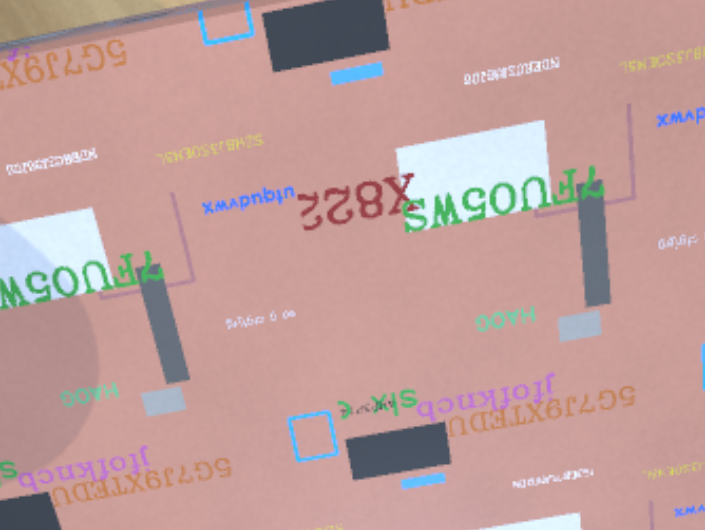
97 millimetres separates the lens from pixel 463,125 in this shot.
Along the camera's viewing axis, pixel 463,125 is 97 millimetres out.
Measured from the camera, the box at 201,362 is 103 millimetres away.
